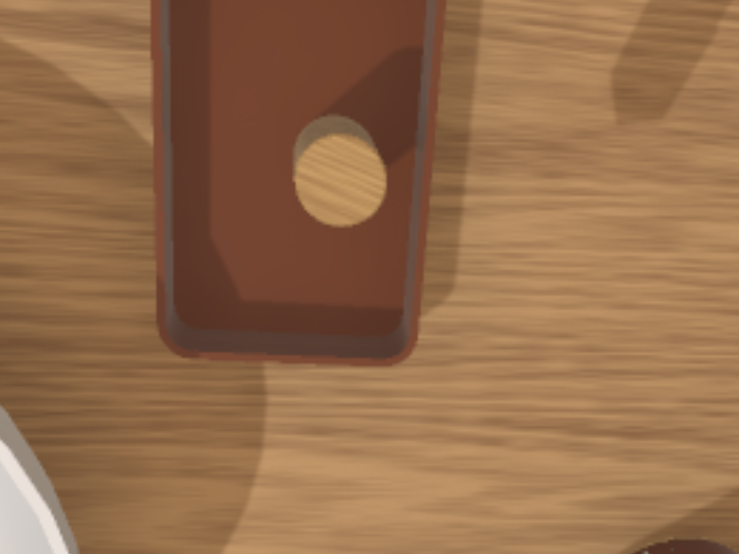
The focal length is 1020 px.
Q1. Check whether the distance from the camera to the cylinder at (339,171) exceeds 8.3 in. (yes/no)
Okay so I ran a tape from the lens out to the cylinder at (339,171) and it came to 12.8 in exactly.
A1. yes

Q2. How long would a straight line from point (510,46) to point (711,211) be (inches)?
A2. 4

